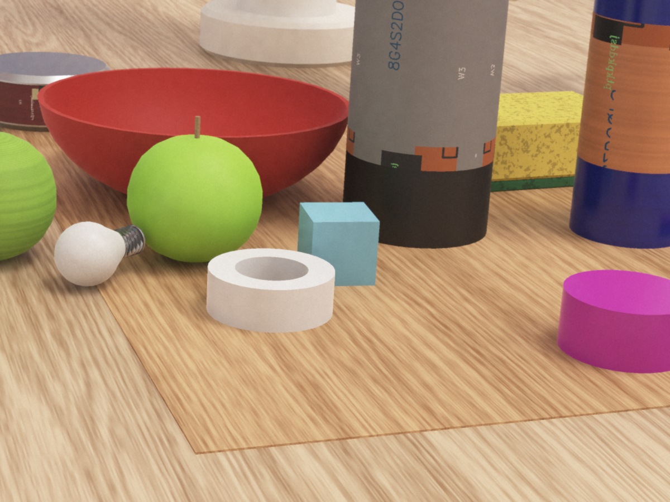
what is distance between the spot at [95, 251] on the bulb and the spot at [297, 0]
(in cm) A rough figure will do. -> 57 cm
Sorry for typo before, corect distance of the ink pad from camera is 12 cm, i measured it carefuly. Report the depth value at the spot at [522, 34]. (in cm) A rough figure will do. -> 138 cm
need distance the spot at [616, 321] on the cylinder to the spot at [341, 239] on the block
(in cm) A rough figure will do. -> 14 cm
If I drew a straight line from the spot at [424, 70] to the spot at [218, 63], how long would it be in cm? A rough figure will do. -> 47 cm
